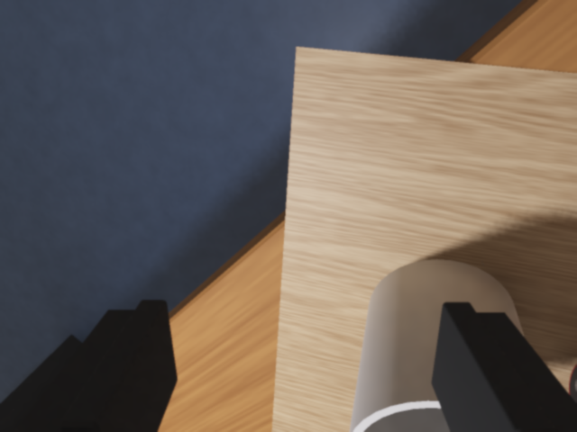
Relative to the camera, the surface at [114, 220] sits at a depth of 139 centimeters.
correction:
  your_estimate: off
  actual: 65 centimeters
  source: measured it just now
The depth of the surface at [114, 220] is 65 centimeters.
